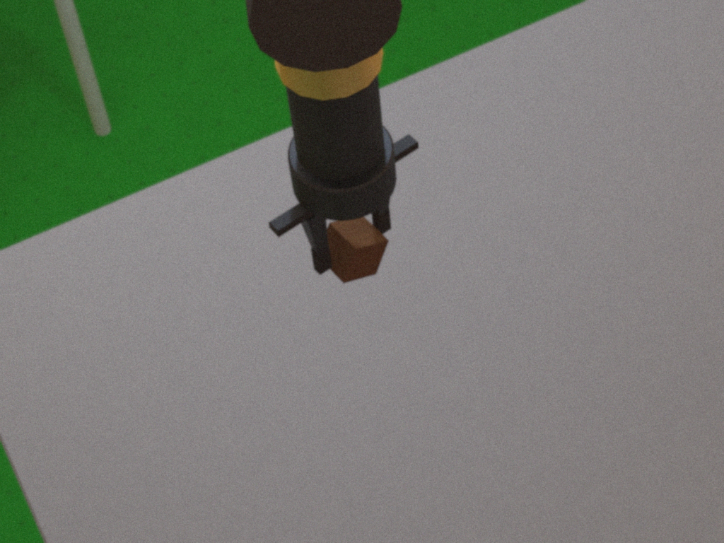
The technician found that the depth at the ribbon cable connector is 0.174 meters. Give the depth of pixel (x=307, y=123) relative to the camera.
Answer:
That's 0.833 meters.
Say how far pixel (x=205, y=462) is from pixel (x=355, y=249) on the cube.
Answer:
The distance is about 0.303 meters.
